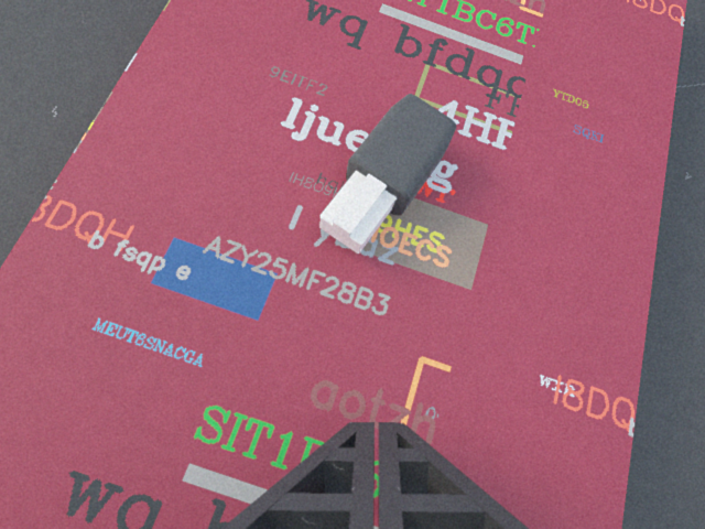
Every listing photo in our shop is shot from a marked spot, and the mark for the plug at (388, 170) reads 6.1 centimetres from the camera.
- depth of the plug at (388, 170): 6.1 centimetres
